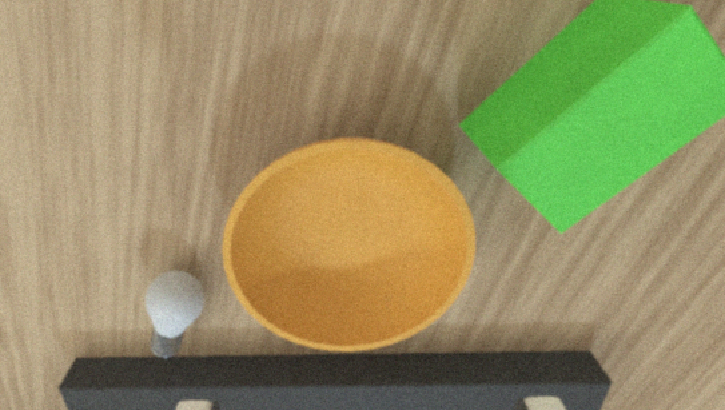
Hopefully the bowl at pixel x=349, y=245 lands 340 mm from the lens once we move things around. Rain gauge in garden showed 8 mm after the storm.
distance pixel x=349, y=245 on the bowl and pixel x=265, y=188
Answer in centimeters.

Roughly 4.7 cm

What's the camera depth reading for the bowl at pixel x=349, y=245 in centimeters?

Roughly 19.8 cm

